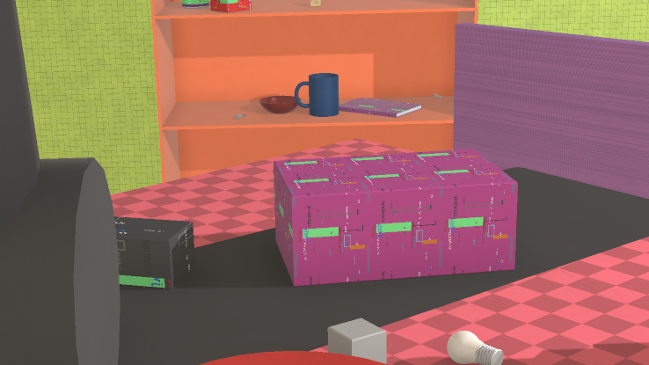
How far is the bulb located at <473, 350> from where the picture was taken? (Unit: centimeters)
63.5

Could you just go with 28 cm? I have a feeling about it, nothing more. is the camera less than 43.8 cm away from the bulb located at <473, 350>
Nope

